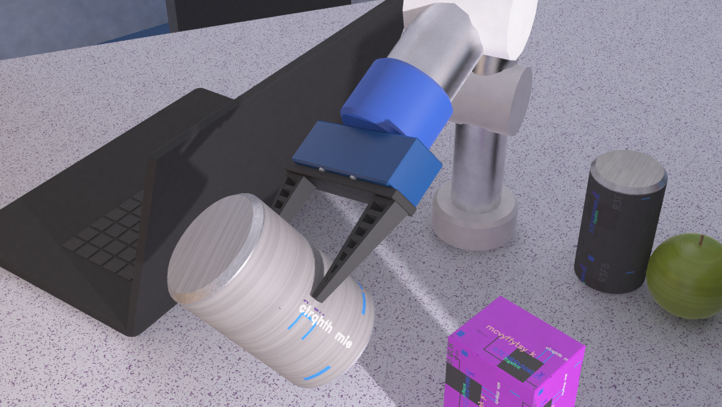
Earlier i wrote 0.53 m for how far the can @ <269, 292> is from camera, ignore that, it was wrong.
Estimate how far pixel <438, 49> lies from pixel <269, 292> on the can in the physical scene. ~0.183 m
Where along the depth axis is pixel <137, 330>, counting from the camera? It's roughly 0.822 m from the lens.
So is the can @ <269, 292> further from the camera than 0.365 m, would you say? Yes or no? yes
